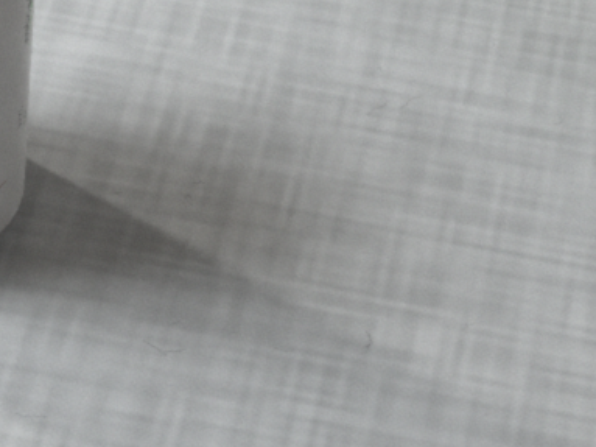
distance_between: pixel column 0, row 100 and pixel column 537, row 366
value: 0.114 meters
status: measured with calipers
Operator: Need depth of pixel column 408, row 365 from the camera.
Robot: Roughly 0.58 meters
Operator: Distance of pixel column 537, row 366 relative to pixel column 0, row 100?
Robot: 0.114 meters
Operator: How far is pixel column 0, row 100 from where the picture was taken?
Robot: Roughly 0.563 meters
